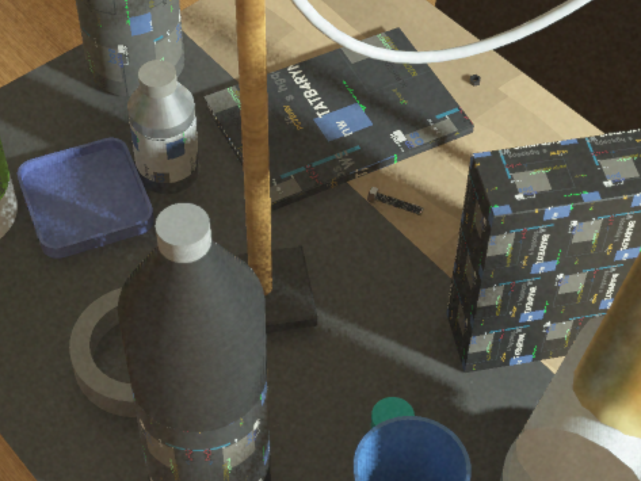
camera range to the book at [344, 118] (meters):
1.21
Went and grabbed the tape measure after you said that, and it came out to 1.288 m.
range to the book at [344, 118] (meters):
1.288
